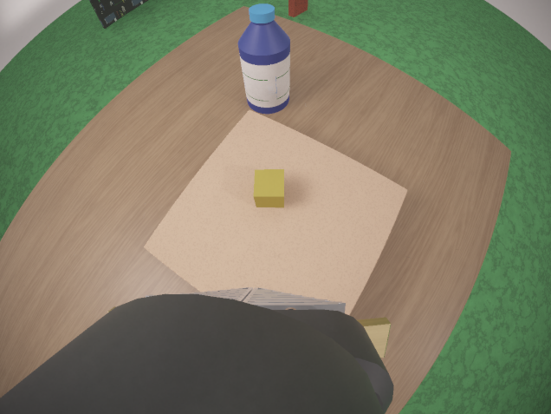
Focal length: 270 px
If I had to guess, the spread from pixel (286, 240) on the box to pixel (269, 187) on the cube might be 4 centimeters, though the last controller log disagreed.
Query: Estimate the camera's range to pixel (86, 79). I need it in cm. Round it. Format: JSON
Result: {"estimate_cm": 146}
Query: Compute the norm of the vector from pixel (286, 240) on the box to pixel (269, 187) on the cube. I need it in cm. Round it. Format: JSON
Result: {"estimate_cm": 5}
